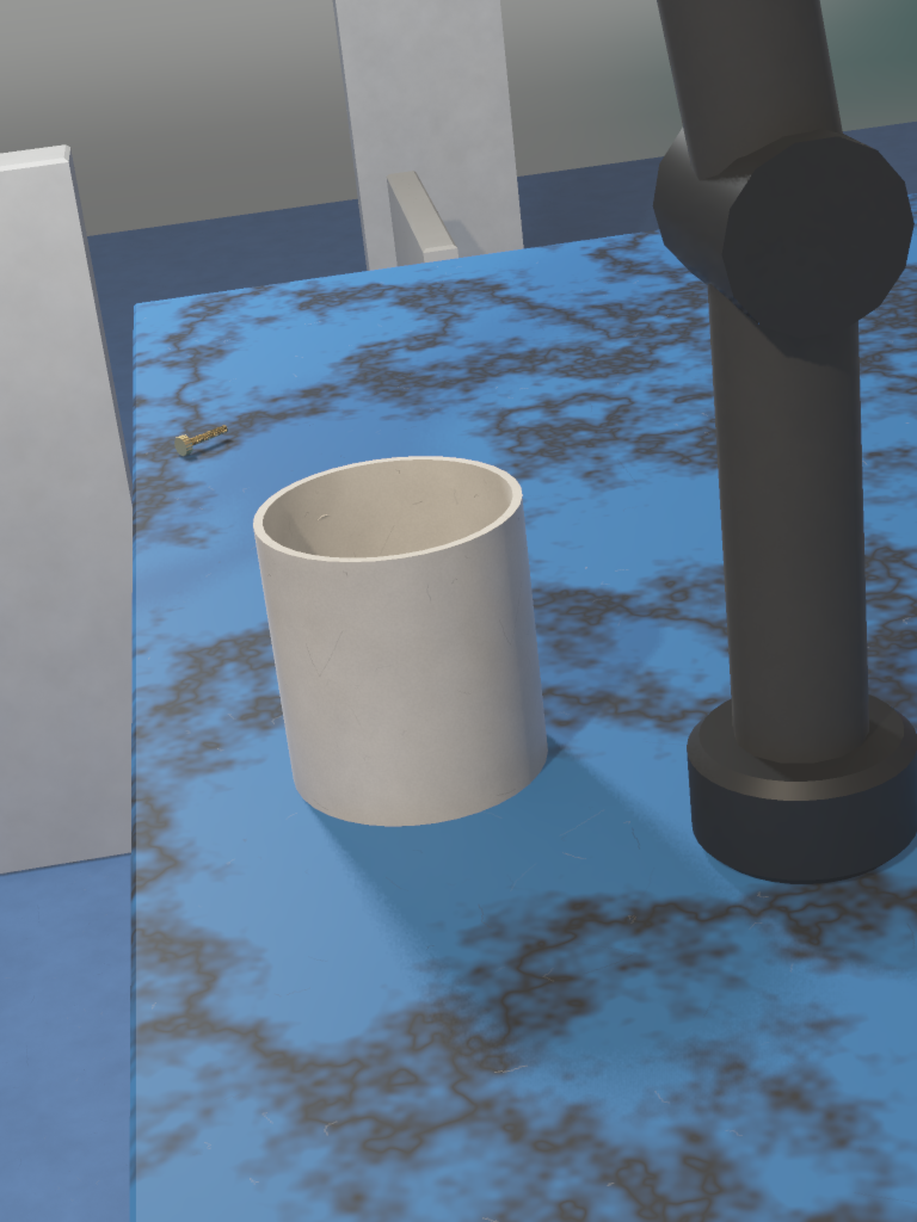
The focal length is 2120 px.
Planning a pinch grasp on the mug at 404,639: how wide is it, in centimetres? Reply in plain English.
Roughly 8.5 cm.
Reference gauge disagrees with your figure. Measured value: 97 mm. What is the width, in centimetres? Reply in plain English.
9.7 cm
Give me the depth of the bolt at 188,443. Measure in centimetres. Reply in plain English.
The camera is 115.3 cm from the bolt at 188,443.
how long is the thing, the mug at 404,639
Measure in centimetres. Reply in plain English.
It's 14.4 cm long.
